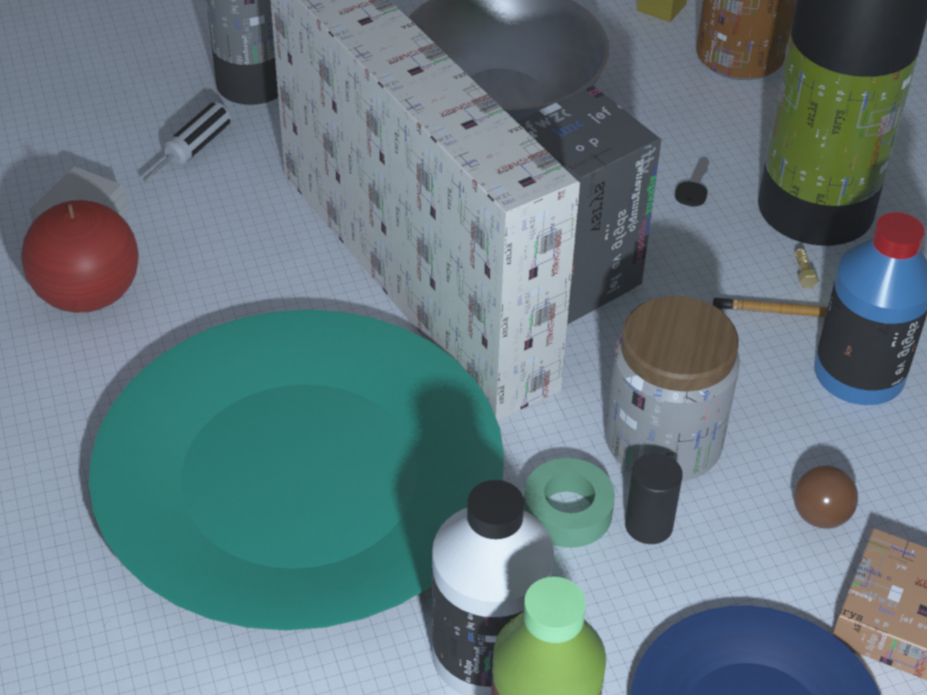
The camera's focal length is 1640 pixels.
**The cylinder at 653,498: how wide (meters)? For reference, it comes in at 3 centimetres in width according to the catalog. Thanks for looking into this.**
0.03 m

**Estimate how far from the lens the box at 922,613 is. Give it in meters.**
roughly 0.97 m

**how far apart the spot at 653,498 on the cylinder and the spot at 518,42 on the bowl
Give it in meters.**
roughly 0.513 m

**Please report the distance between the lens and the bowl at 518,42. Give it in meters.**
roughly 1.375 m

